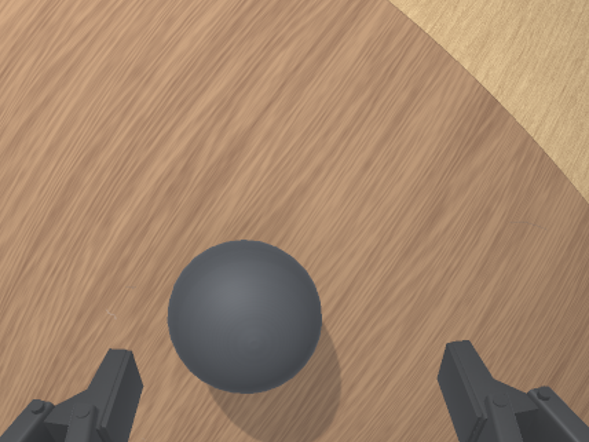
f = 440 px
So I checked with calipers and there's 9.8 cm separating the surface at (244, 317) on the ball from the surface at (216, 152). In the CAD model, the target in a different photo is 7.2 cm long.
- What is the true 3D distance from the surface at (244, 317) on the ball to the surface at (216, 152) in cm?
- 9.8 cm
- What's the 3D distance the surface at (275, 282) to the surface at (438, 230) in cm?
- 12.9 cm
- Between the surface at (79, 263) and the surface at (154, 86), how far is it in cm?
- 10.3 cm
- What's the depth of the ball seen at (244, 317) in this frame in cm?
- 16.9 cm
